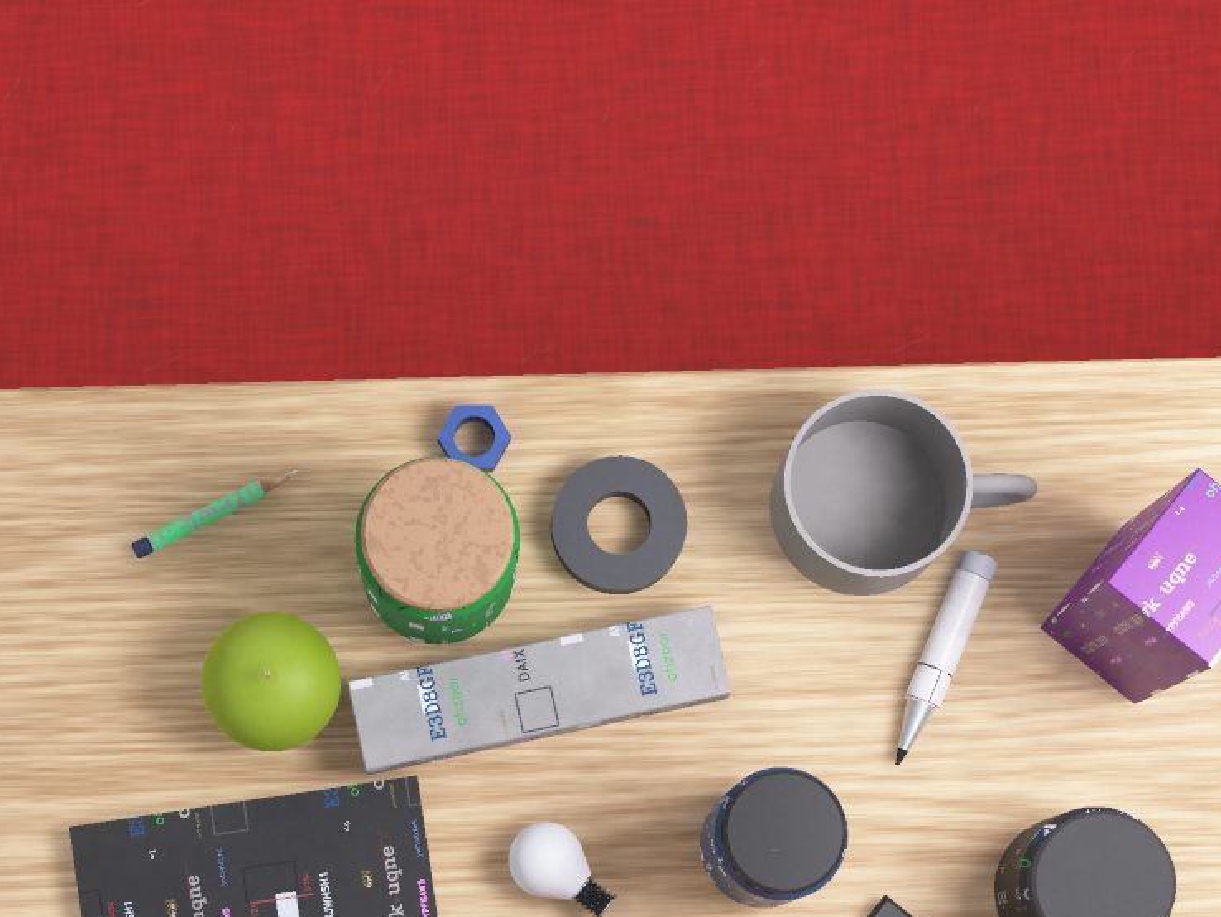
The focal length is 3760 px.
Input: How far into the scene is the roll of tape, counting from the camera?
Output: It's about 1.89m away.
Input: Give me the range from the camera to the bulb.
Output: That's 1.85m.
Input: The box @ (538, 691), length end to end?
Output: That's around 0.18m.
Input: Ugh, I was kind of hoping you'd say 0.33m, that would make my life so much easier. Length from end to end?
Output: Somewhere around 0.18m.
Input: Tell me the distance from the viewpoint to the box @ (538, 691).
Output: I'd estimate 1.86m.
